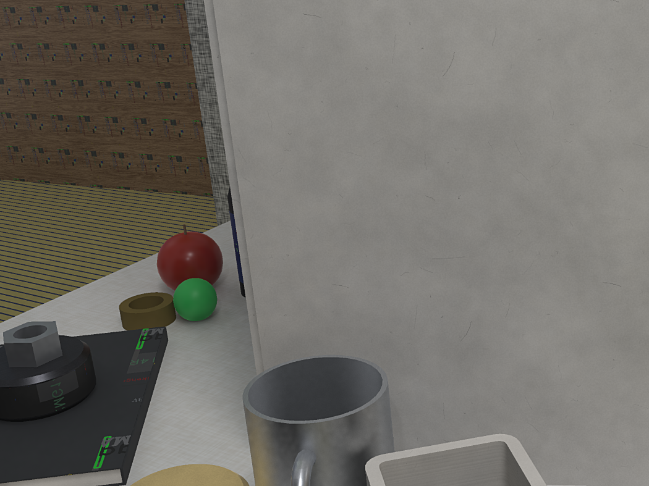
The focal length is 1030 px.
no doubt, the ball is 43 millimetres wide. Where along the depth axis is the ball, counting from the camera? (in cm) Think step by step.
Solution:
Physical size = 4.3 cm (as stated)
Edges: (179, 314), (210, 284)
Size in pixels = sqrt((210 - 179)^2 + (314 - 284)^2) = 43 px
Distance = focal length * physical size / size in pixels = 1030 * 4.3 / 43 = 103.0 cm
